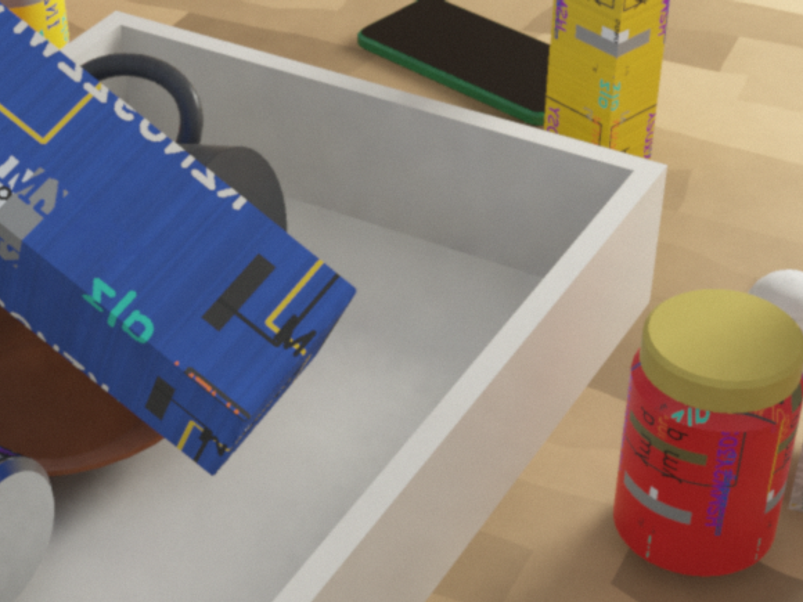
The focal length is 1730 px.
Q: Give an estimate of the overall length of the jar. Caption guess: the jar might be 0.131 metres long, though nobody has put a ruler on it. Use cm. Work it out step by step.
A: Distance from the camera: about 65.8 cm
Opposite edges: (679, 571), (735, 290)
Size in pixels = sqrt((735 - 679)^2 + (571 - 290)^2) = 287 px
Physical size = distance from the camera * size in pixels / focal length = 65.8 * 287 / 1730 = 10.9 cm
